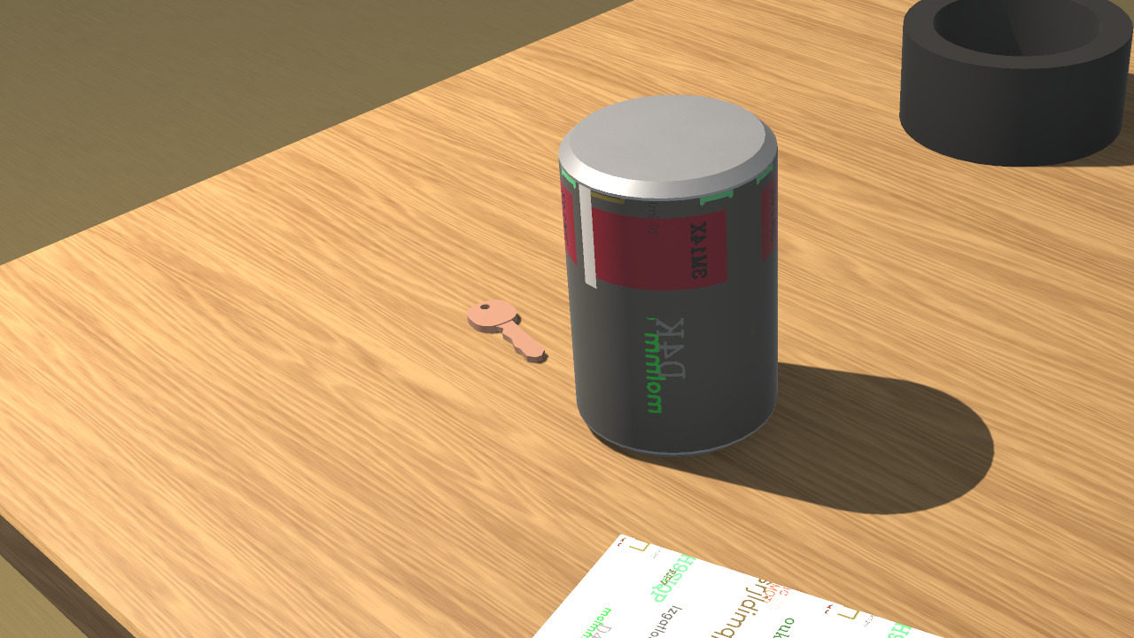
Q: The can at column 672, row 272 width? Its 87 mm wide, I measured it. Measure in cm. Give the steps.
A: True size ~ 8.7 cm (as stated)
So the width is 8.7 cm.
